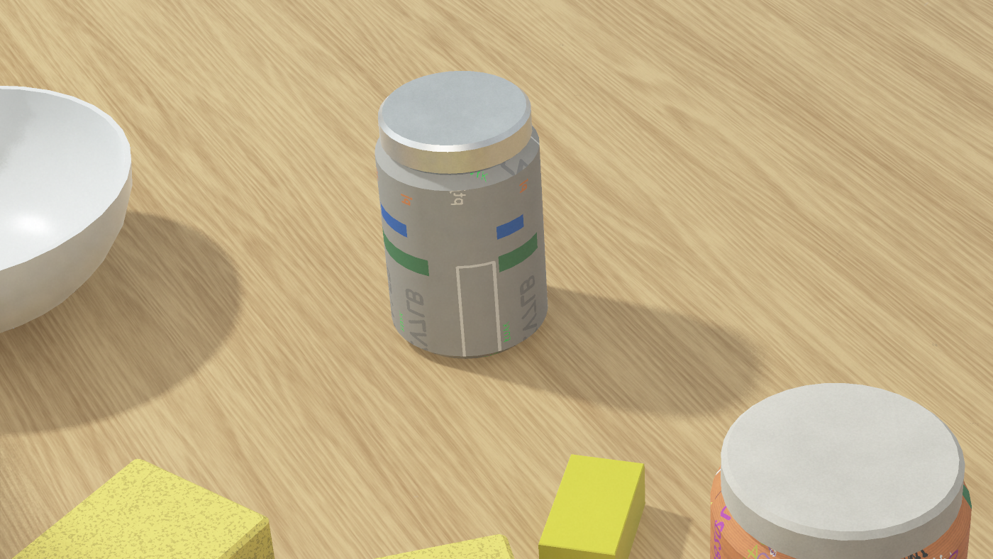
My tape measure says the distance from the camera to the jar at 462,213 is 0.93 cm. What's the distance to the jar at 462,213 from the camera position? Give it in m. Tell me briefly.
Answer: Roughly 0.932 m. The 0.93 cm figure must have the wrong number or unit.
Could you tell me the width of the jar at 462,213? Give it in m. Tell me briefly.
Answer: 0.072 m or so.
